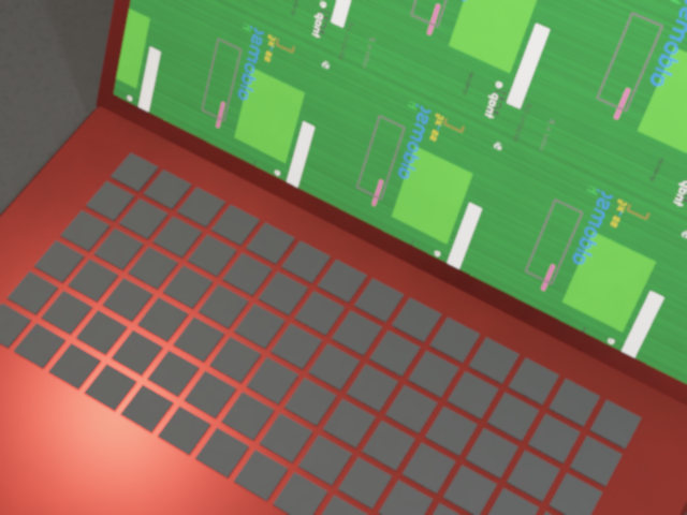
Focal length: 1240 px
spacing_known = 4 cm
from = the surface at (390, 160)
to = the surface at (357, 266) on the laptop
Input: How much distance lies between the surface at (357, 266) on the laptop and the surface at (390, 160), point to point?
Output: 4 cm.
